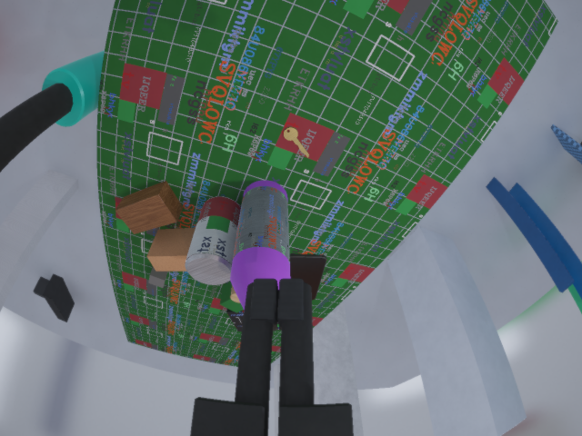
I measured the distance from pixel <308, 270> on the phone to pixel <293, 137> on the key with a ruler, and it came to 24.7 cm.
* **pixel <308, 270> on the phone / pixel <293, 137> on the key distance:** 24.7 cm
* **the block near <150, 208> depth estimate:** 33.3 cm
